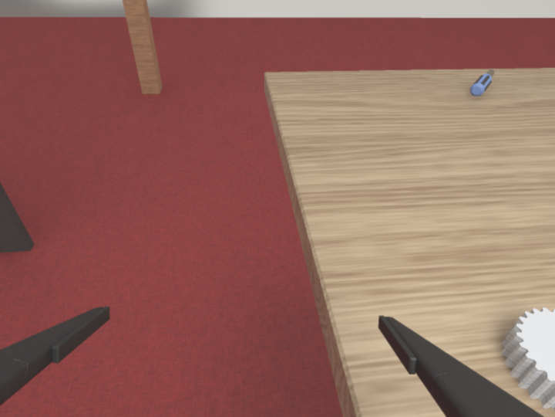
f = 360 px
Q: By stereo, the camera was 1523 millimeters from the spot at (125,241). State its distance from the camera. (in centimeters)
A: 152.3 centimetres.
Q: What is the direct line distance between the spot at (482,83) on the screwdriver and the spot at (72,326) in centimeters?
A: 62.9 centimetres.
